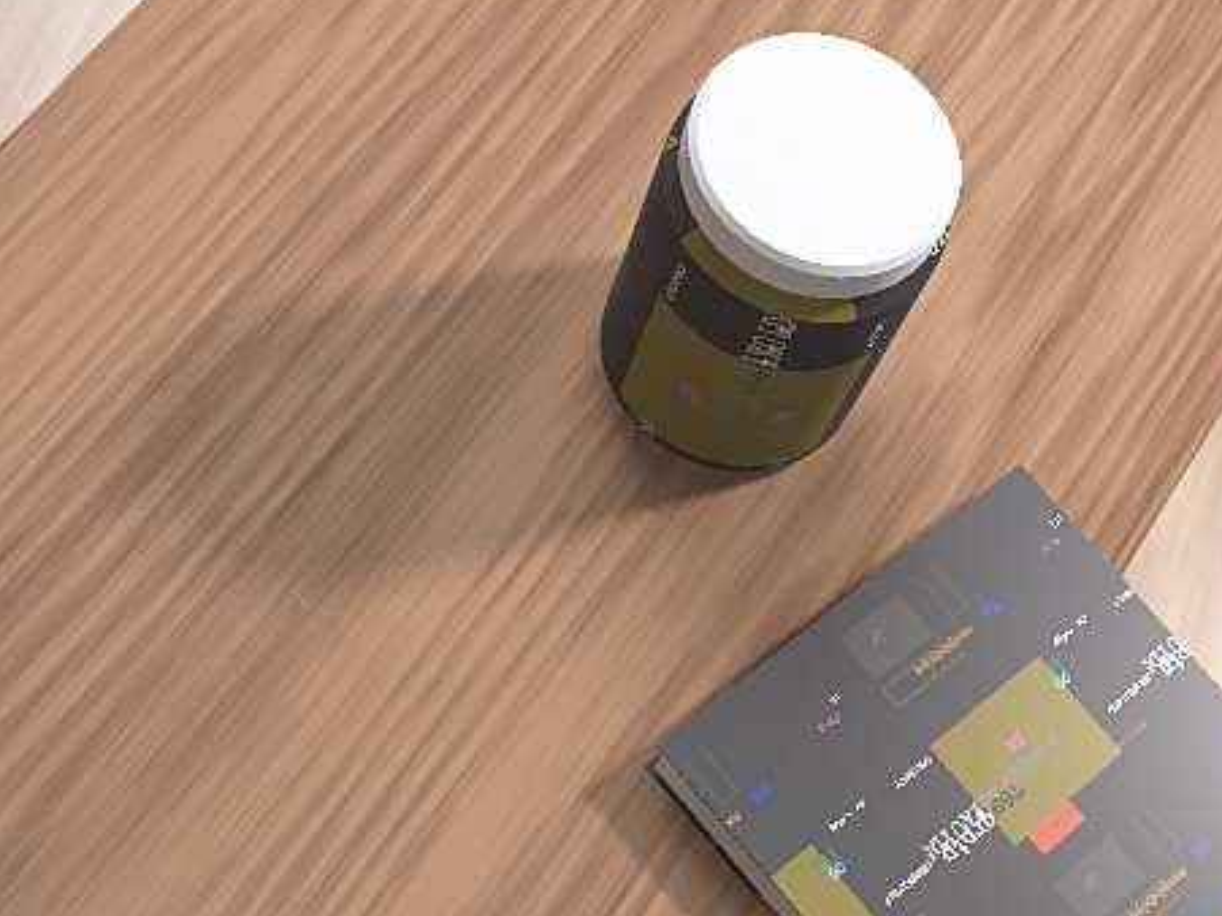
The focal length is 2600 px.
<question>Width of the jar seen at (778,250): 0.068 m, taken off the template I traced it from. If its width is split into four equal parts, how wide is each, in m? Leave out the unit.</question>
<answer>0.017</answer>
